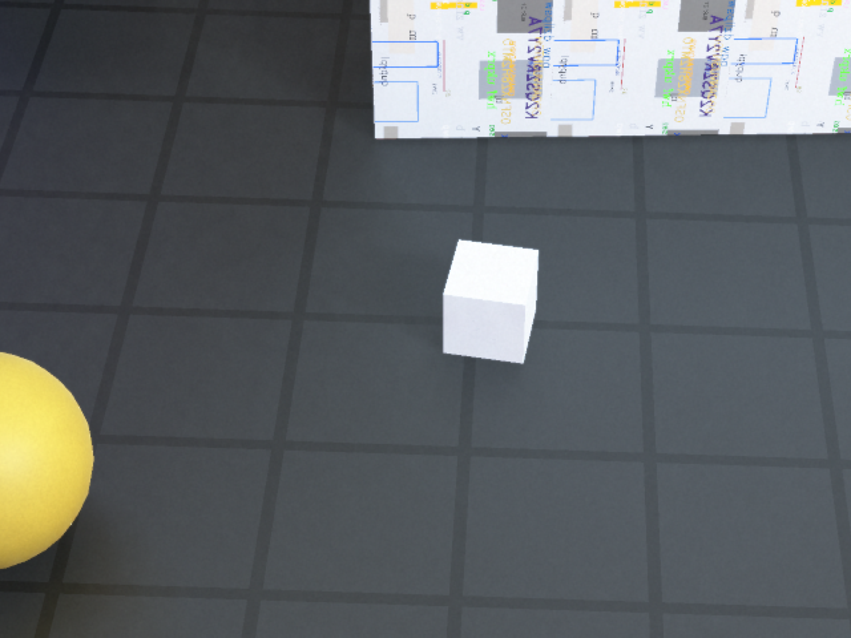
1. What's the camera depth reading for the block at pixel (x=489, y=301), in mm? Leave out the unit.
526
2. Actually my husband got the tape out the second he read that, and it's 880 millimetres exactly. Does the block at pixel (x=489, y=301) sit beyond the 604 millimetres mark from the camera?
Yes
